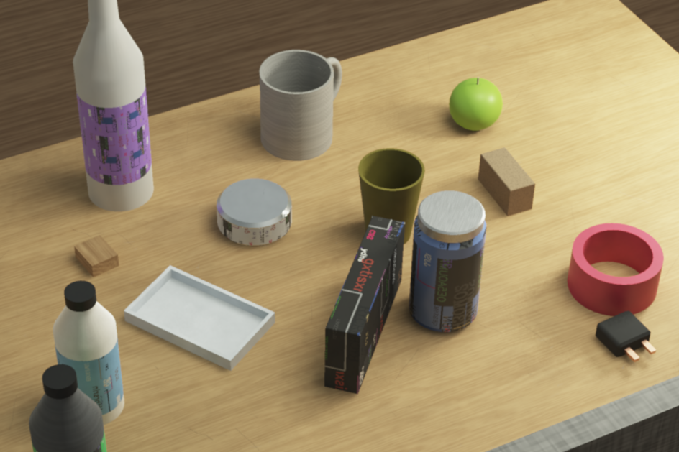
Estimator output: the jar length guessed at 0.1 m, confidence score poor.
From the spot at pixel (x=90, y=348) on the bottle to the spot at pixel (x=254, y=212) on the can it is 0.33 m.
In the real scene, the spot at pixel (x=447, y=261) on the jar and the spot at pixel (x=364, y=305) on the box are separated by 0.1 m, point to point.
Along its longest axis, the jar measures 0.15 m.
